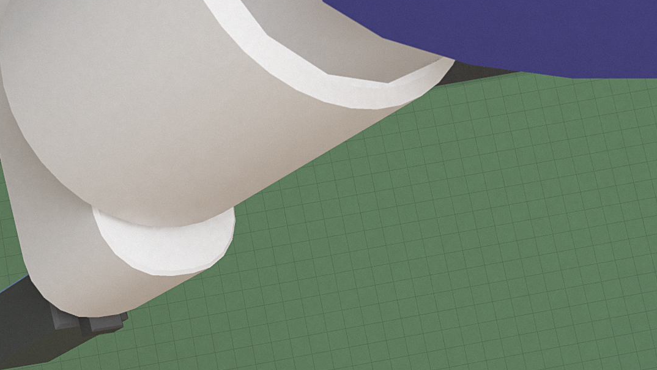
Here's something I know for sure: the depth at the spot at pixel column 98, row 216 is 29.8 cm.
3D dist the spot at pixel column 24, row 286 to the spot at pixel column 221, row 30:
11 cm
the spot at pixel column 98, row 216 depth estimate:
29.8 cm
